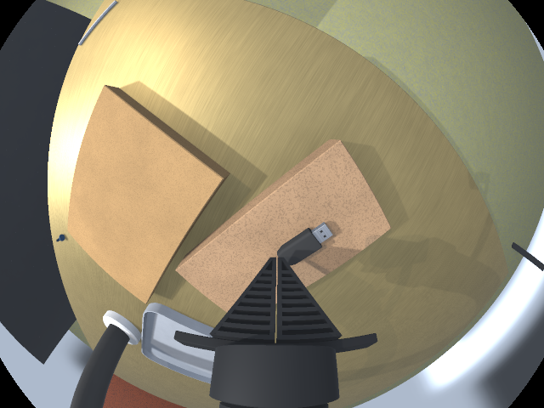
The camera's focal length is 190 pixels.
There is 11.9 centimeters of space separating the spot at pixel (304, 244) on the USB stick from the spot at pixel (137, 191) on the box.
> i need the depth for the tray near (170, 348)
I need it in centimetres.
21.3
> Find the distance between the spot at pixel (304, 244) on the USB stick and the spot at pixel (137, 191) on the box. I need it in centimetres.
11.9
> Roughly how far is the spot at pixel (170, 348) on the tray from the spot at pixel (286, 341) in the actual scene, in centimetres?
27.8
